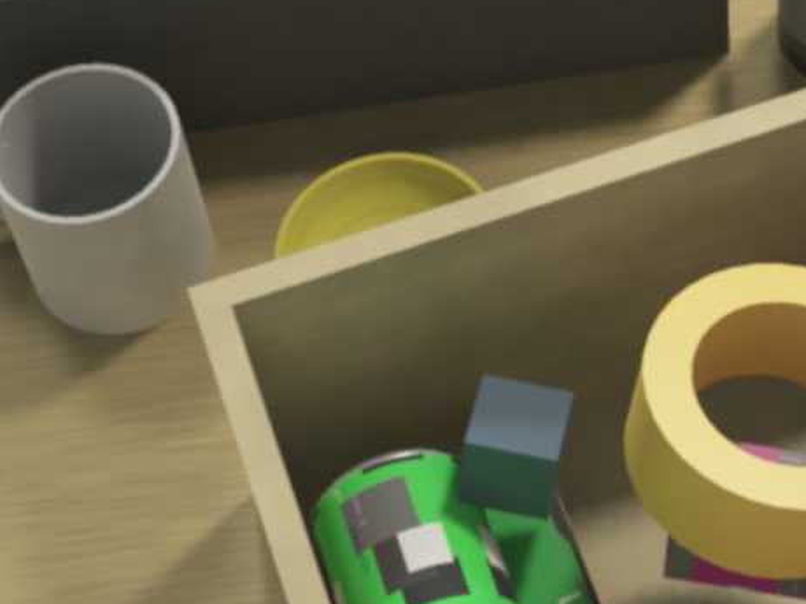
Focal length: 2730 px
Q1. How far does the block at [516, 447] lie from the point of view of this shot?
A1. Roughly 104.4 cm

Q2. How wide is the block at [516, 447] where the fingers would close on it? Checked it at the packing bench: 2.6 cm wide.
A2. 2.6 cm

